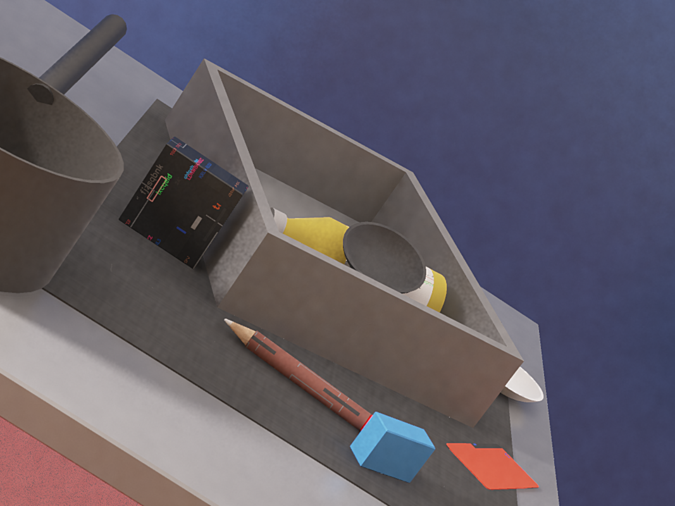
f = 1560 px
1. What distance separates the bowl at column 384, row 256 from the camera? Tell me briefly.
Roughly 1.375 m.
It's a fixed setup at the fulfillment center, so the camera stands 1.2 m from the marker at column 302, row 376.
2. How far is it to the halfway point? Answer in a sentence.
It works out to 0.6 m.
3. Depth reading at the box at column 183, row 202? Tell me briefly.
1.268 m.
